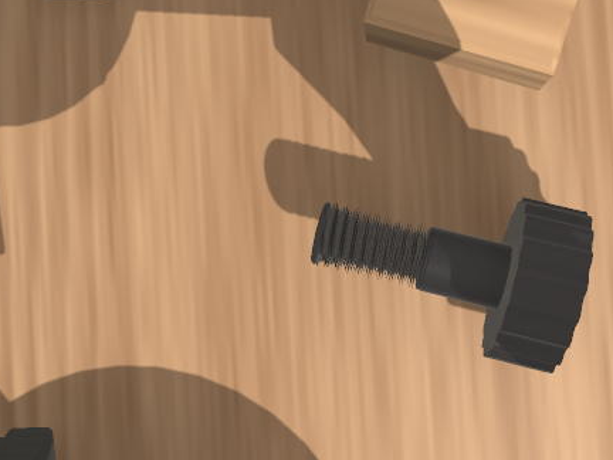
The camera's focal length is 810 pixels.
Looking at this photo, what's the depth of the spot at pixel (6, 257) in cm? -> 16.8 cm.
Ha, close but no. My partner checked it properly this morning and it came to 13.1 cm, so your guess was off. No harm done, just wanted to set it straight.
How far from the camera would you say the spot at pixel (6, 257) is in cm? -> 13.1 cm.
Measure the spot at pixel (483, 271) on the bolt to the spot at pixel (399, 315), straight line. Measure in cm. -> 2.1 cm.
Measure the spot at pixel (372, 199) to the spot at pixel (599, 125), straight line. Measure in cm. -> 3.5 cm.
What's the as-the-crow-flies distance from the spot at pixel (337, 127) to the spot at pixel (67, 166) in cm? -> 4.3 cm.
